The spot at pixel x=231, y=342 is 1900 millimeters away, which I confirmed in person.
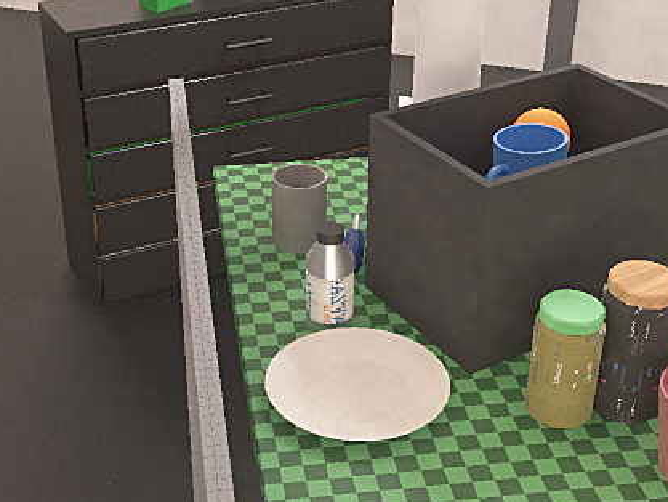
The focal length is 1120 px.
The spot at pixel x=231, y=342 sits 1900 millimeters from the camera.
